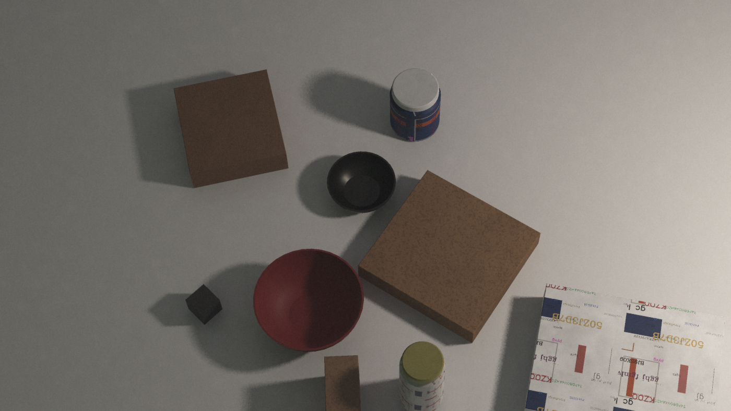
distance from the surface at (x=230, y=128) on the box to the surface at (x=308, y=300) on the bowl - 0.3 metres.
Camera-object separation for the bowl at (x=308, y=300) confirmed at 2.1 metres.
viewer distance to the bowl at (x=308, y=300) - 2.1 metres.
